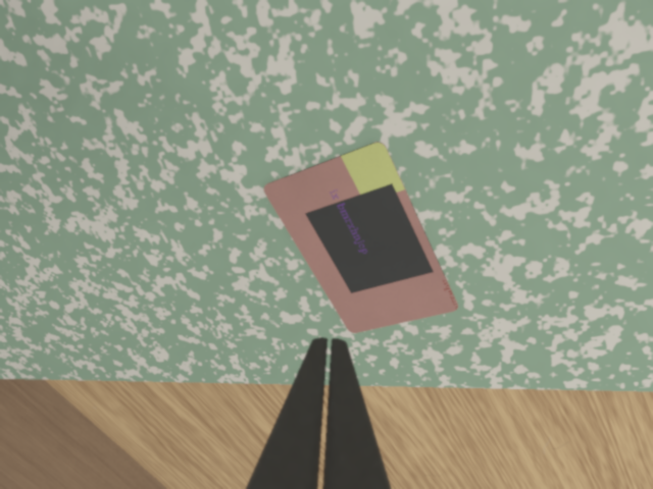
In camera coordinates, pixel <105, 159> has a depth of 9 inches.
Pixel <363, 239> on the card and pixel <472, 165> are 2 inches apart.
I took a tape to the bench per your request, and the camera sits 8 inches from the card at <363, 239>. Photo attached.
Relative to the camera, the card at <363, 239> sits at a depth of 8 inches.
